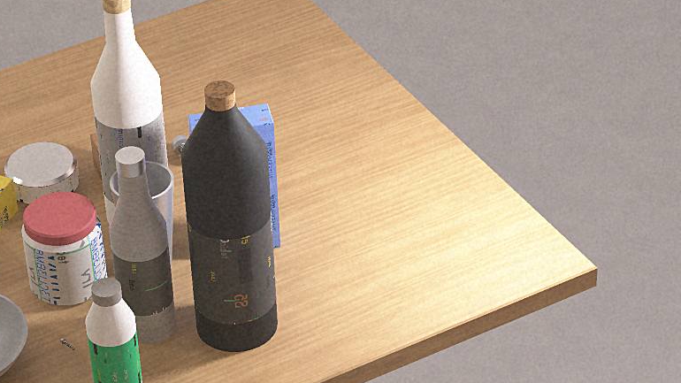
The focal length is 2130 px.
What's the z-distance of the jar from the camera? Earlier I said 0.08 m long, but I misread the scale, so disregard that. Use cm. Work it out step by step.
Actual size: about 12.4 cm
Opposite edges: (56, 192), (72, 304)
Size in the image = sqrt((72 - 56)^2 + (304 - 192)^2) = 113 px
Distance = focal length * actual size / size in the image = 2130 * 12.4 / 113 = 233.7 cm
